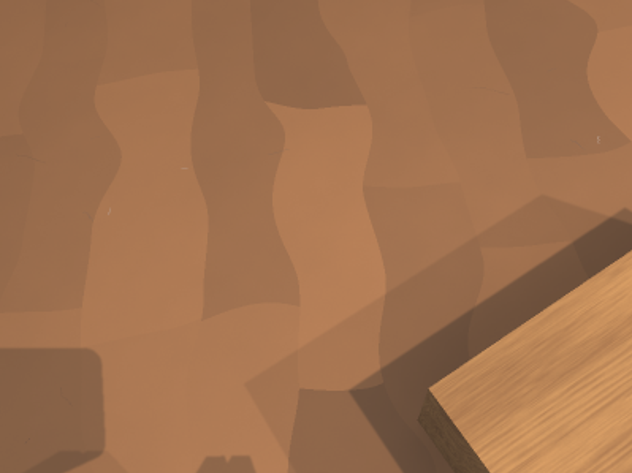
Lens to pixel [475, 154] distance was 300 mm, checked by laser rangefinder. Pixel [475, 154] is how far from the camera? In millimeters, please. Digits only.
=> 300
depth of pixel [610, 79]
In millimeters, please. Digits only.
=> 314
